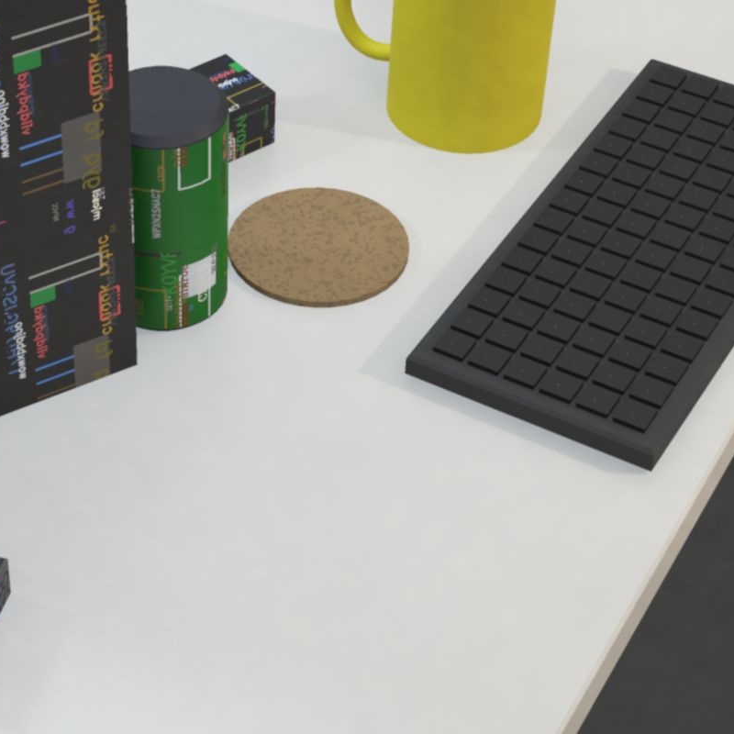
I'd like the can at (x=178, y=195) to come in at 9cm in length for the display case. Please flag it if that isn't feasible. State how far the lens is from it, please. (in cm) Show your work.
True size ≈ 13.1 cm
Edge pixels: (178, 67), (185, 327)
Apparent size = √((185 - 178)² + (327 - 67)²) = 260 px
Focal length ≈ 2170 px
Distance = focal length · true size / apparent size = 2170 · 13.1 / 260 = 109.3 cm
